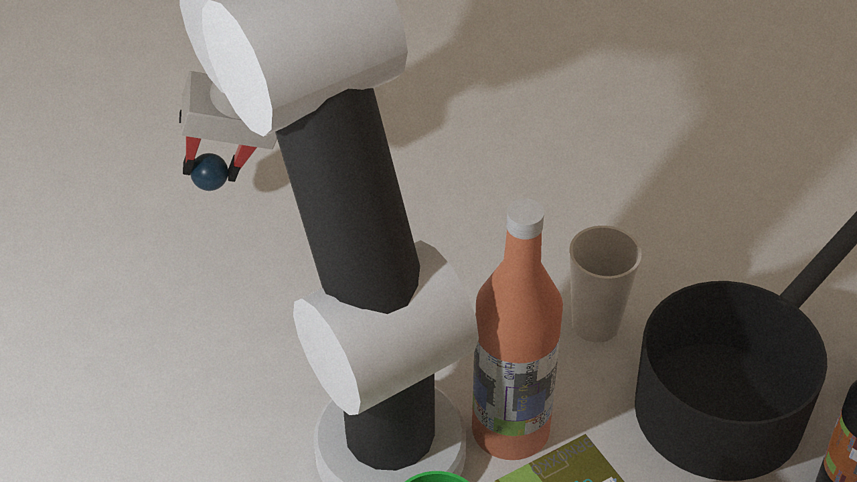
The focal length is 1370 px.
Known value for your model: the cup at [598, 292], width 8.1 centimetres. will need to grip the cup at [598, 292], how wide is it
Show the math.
Physical size = 8.1 cm (your figure)
Answer: 8.1 cm
